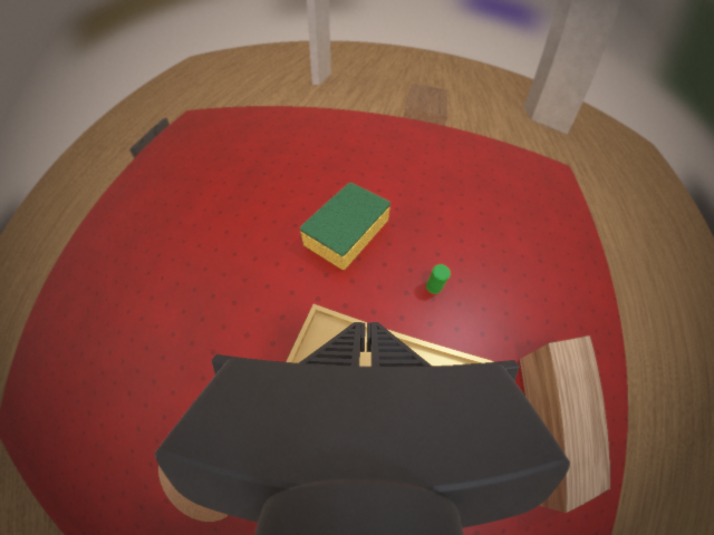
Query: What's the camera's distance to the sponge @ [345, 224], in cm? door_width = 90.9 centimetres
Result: 30.4 centimetres
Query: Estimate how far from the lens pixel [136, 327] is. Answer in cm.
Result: 26.3 centimetres
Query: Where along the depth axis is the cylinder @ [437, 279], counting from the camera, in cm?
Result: 27.1 centimetres
